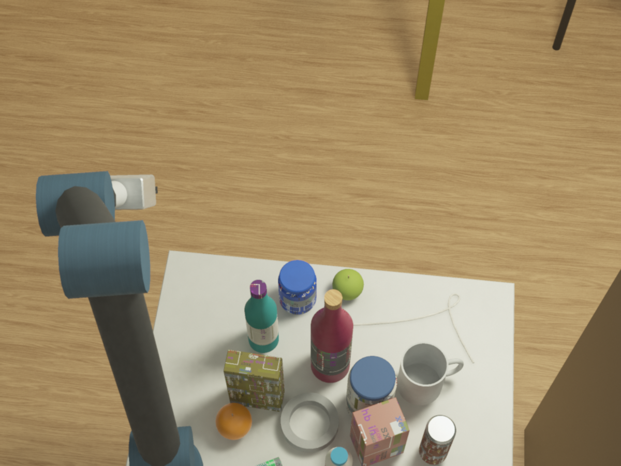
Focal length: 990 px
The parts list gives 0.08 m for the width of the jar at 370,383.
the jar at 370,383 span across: 0.08 m
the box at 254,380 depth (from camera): 1.5 m
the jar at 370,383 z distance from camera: 1.51 m
